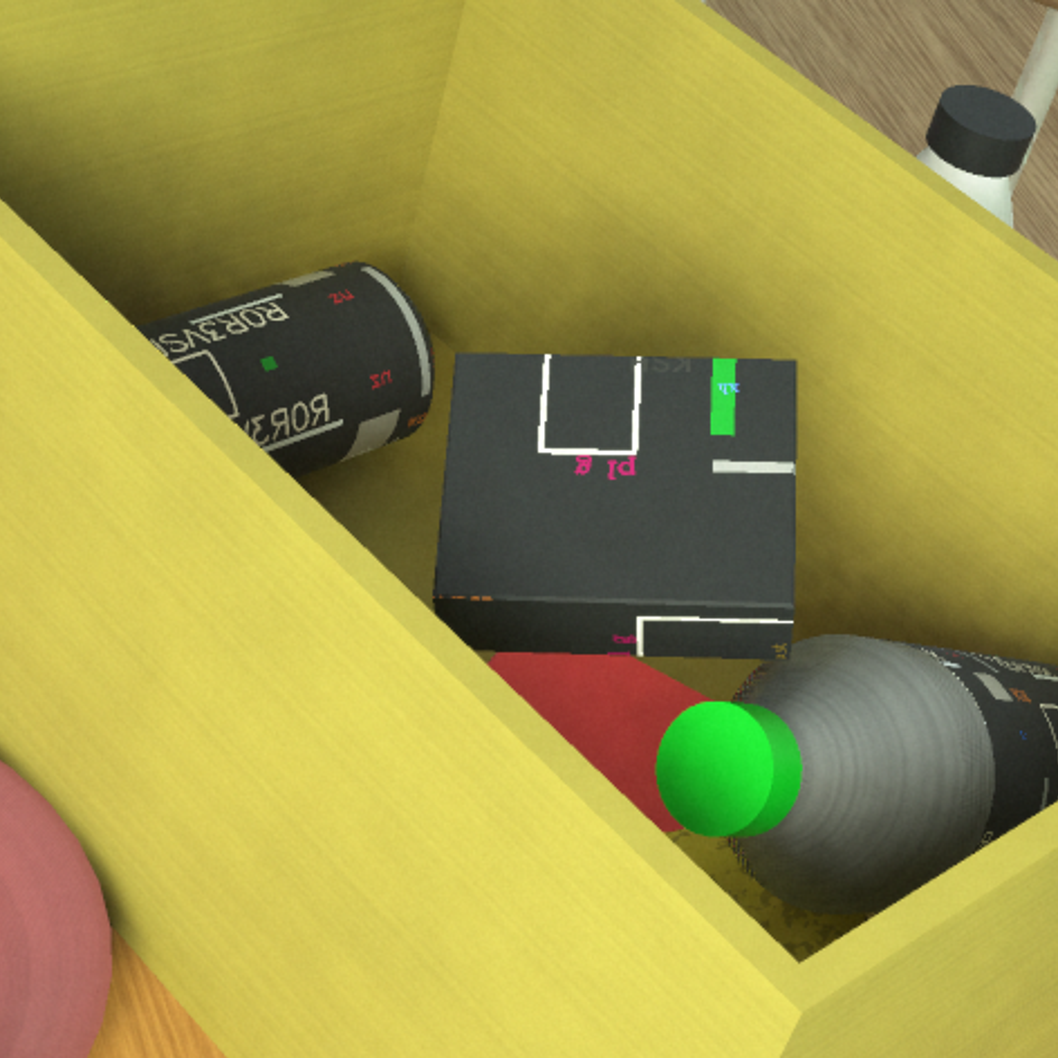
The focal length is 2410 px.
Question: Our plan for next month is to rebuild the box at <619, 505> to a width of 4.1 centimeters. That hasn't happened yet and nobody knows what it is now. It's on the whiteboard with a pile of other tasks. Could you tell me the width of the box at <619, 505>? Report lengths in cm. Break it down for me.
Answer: Depth: about 56.6 cm
Edges: (442, 502), (794, 510)
Apparent size = sqrt((794 - 442)^2 + (510 - 502)^2) = 352 px
Real size = depth * apparent size / focal length = 56.6 * 352 / 2410 = 8.3 cm
